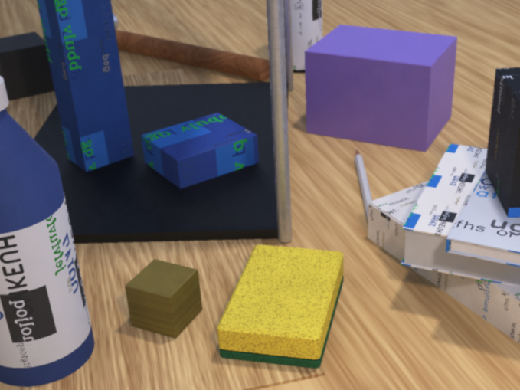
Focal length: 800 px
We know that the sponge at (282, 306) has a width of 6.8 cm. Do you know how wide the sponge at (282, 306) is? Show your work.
Actual size = 6.8 cm (from the question)
So the width is 6.8 cm.
